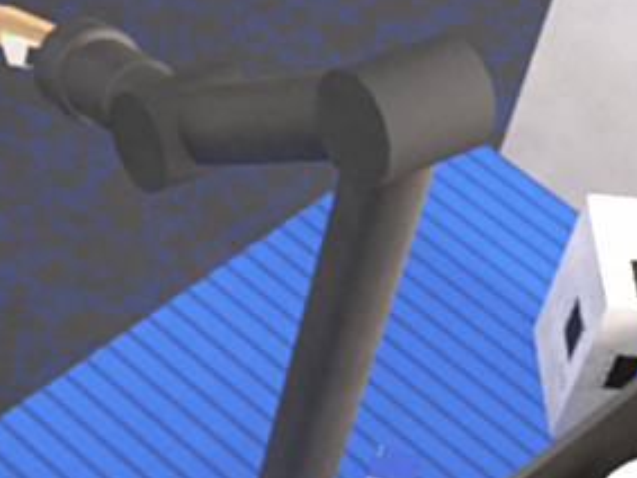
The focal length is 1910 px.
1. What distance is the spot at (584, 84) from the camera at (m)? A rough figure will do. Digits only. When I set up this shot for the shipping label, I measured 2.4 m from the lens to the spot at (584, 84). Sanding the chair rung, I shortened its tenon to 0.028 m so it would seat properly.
2.4
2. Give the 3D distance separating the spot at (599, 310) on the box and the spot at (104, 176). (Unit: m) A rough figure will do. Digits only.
1.6
